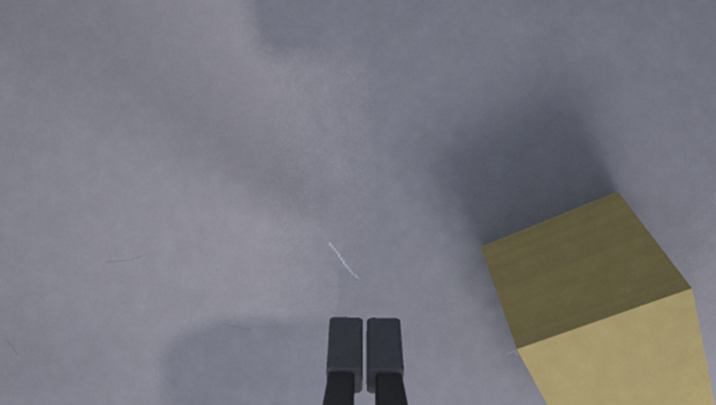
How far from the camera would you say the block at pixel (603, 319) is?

0.13 metres

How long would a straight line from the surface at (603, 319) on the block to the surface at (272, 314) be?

0.105 metres

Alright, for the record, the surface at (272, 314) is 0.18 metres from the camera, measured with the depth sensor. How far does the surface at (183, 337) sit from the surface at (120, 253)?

0.041 metres

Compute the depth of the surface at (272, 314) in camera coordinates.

0.18 metres

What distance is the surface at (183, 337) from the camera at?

0.185 metres

